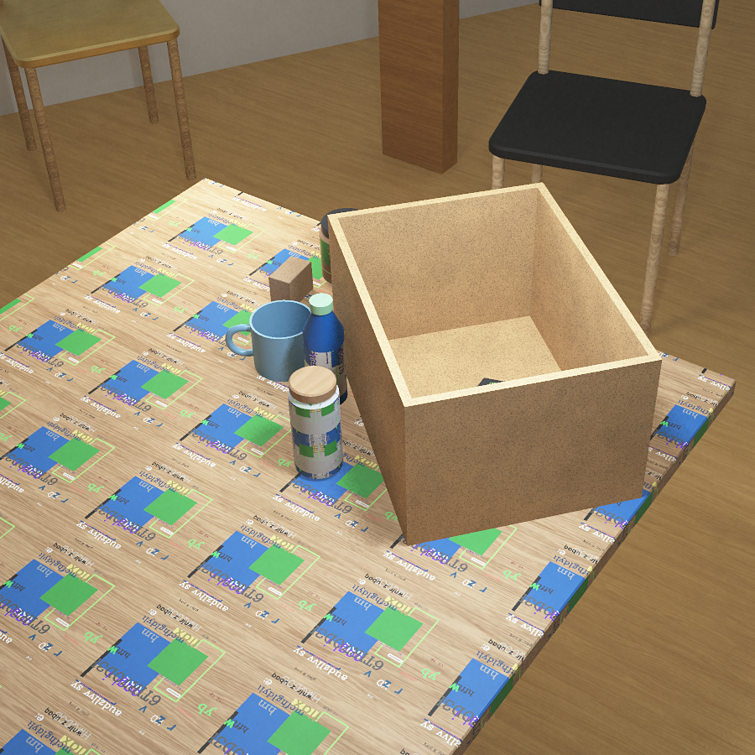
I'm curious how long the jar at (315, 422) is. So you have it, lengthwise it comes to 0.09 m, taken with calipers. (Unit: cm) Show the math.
Real size ≈ 9.0 cm (your figure)
No estimate is needed, so the answer is 9.0 cm.
